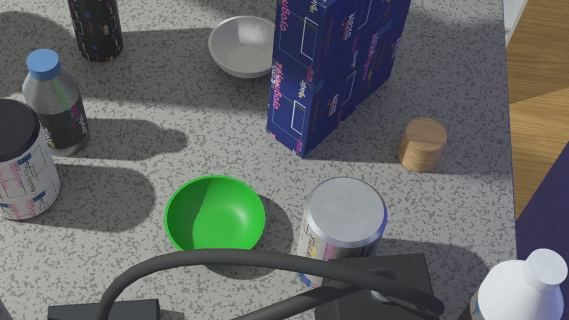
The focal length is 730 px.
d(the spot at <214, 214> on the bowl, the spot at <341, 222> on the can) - 17 cm.
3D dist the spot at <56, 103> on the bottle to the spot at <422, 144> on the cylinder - 37.8 cm.
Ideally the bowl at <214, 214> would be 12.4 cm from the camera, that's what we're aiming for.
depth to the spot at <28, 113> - 68 cm.
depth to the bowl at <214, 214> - 75.4 cm.
